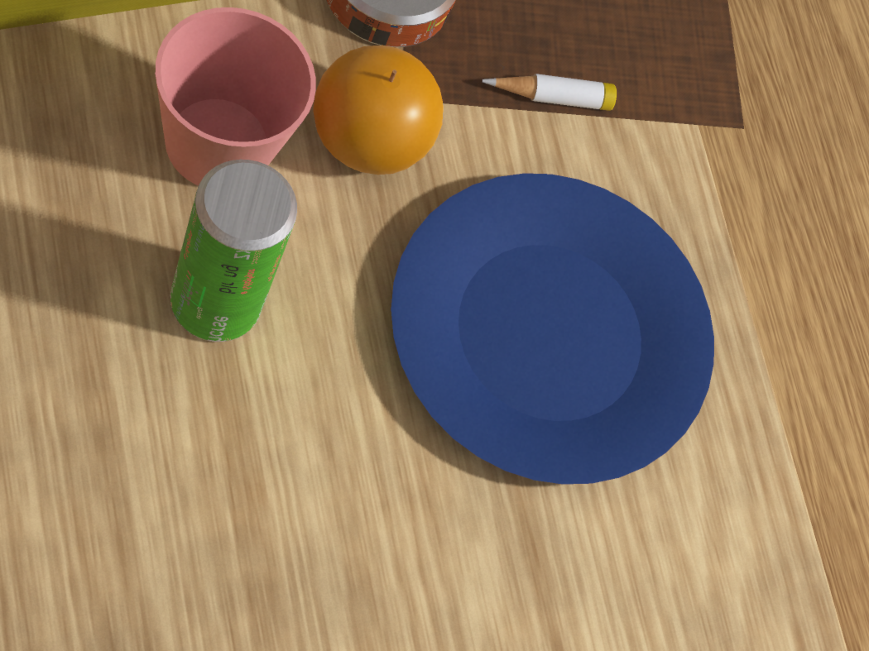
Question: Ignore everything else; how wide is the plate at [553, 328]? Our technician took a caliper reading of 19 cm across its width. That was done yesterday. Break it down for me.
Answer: Real size ~ 19.0 cm (as stated)
No estimate is needed, so the answer is 19.0 cm.
